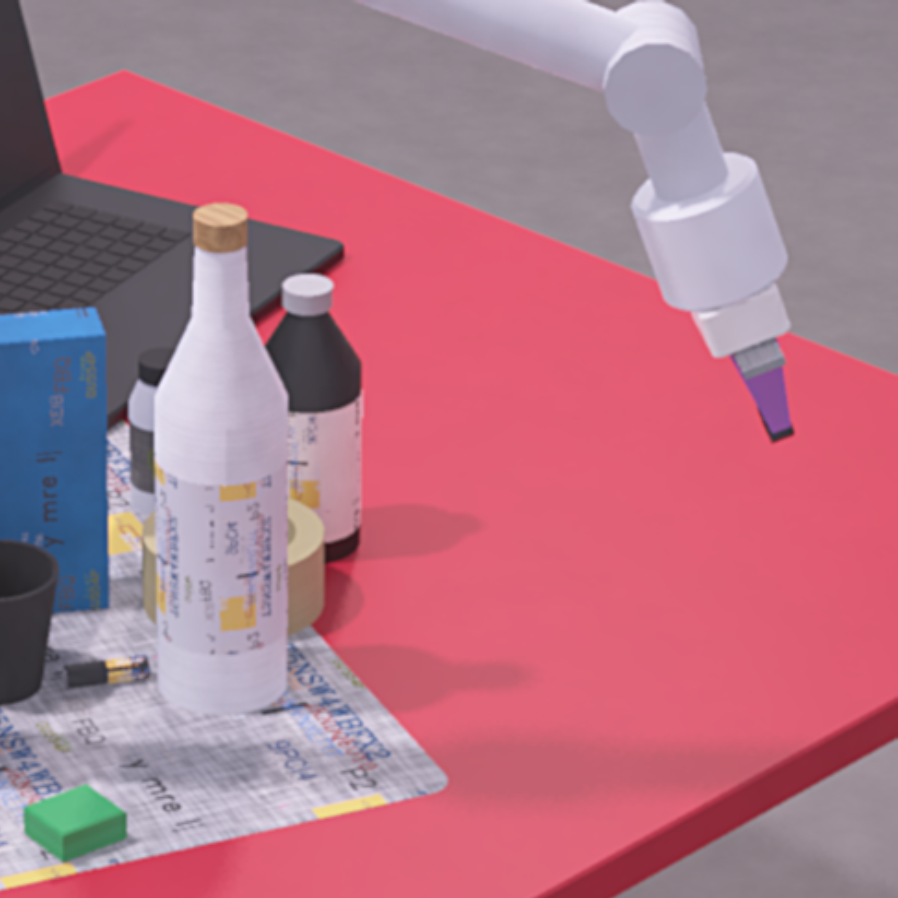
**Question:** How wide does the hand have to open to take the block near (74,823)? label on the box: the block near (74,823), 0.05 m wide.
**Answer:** 0.05 m

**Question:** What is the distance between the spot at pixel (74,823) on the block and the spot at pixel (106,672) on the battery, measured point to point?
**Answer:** 0.19 m

